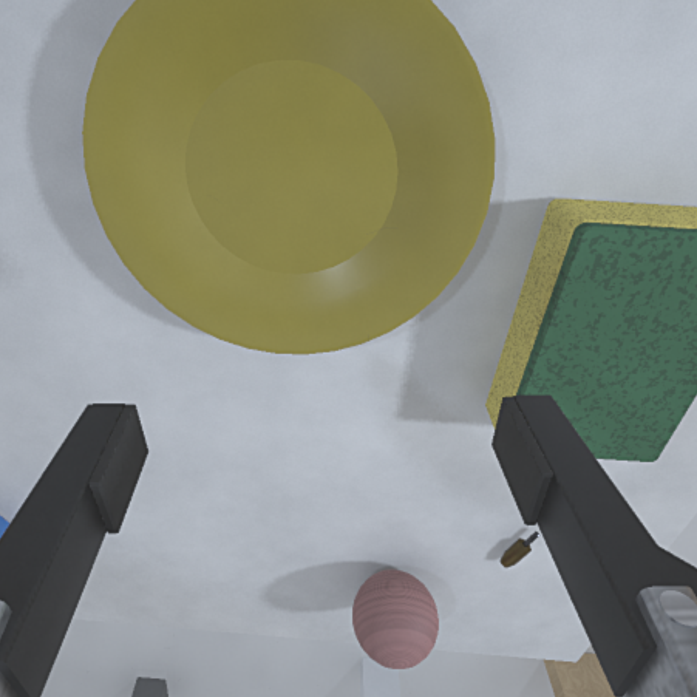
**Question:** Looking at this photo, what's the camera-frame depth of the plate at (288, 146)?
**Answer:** 7.3 inches

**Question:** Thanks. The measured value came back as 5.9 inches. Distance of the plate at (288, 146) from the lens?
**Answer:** 5.9 inches

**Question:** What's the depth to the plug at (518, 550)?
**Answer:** 10.5 inches

